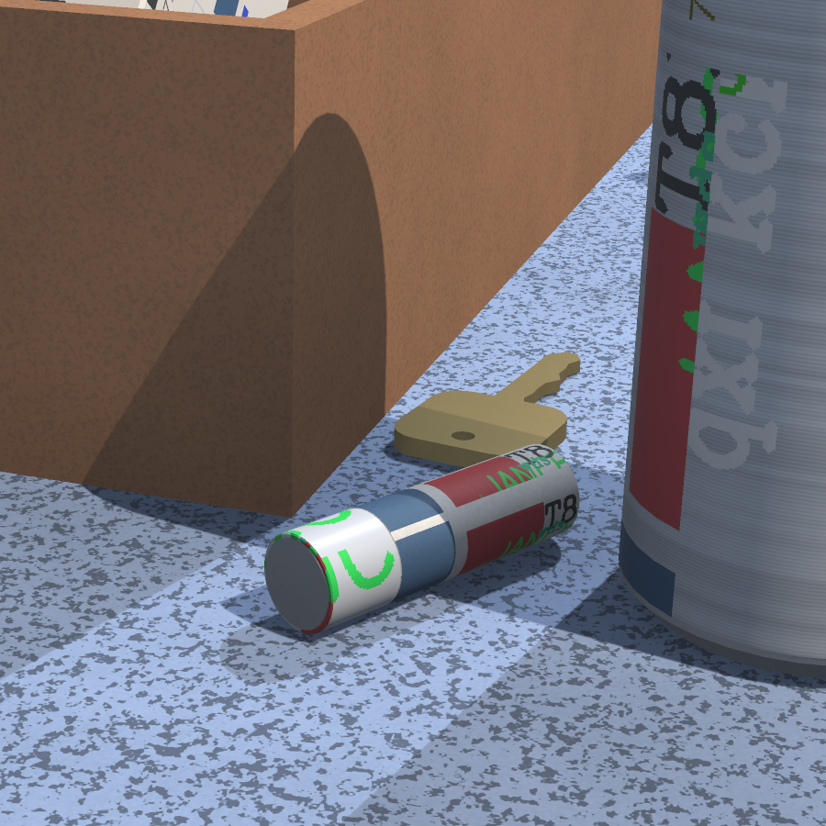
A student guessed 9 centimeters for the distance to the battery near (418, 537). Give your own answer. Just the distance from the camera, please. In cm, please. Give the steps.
Physical size ≈ 1.4 cm
Edge pixels: (403, 490), (440, 582)
Apparent size = √((440 - 403)² + (582 - 490)²) = 99 px
Focal length ≈ 1830 px
Distance = focal length · physical size / apparent size = 1830 · 1.4 / 99 = 25.9 cm
